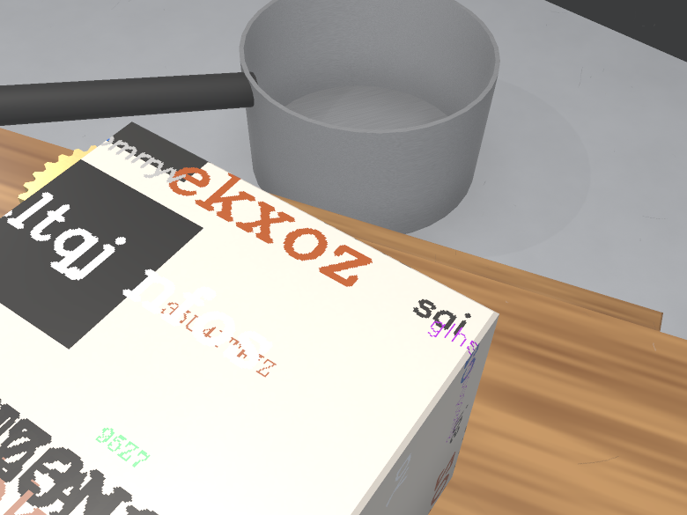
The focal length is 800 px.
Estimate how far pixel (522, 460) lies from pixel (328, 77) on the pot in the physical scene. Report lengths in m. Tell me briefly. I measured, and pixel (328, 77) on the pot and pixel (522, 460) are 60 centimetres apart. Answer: Straight line: 0.6 m.
